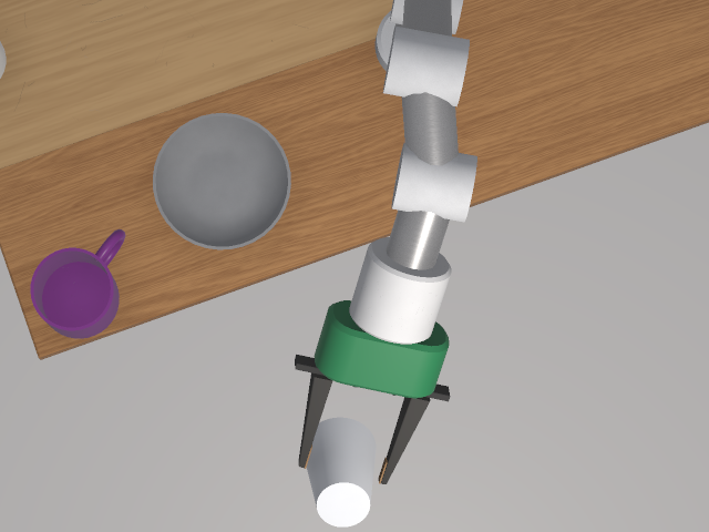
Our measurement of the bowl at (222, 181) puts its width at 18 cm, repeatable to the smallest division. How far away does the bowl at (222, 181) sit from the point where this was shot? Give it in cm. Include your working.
Physical span ≈ 18.0 cm, as given
Edge pixels: (153, 181), (290, 181)
Span in the image = 290 - 153 = 137 px
Focal length ≈ 2080 px
Depth = focal length × physical span / span in the image = 2080 × 18.0 / 137 = 273.3 cm
